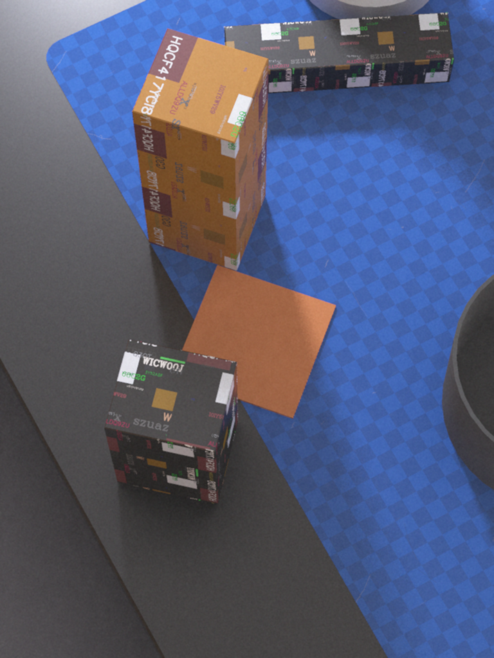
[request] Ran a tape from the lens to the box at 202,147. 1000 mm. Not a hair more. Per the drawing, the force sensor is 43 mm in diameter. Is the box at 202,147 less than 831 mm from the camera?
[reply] no
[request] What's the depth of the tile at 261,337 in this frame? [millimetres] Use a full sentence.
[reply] The tile at 261,337 has a depth from the camera of 1131 mm.
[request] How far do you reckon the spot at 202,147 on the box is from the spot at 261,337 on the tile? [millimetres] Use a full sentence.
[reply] The straight-line distance between the spot at 202,147 on the box and the spot at 261,337 on the tile is 175 mm.
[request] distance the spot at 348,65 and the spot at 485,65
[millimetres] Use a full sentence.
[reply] The direct distance between the spot at 348,65 and the spot at 485,65 works out to 107 mm.
